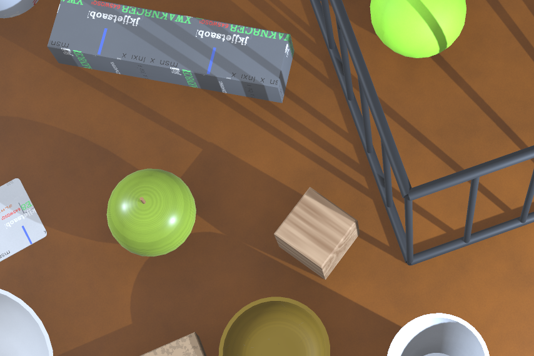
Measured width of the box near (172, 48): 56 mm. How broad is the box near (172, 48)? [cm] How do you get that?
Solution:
Real span = 5.6 cm (as stated)
So the width is 5.6 cm.
